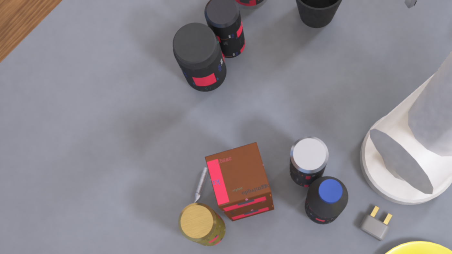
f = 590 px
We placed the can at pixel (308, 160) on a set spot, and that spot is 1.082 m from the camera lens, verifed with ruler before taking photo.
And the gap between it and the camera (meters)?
1.082 m
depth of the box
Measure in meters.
Around 0.995 m
